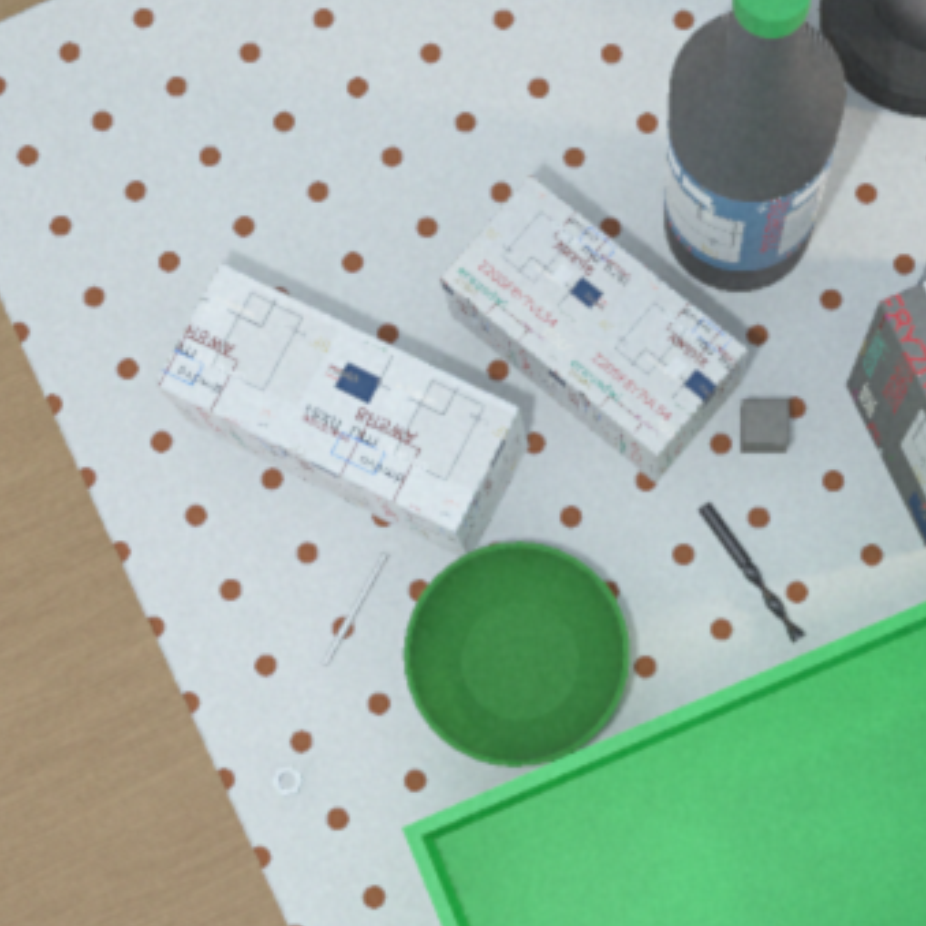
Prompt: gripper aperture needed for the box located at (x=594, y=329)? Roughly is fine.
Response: 8 cm

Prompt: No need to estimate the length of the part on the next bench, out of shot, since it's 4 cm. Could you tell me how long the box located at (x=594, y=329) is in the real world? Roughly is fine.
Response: 14 cm

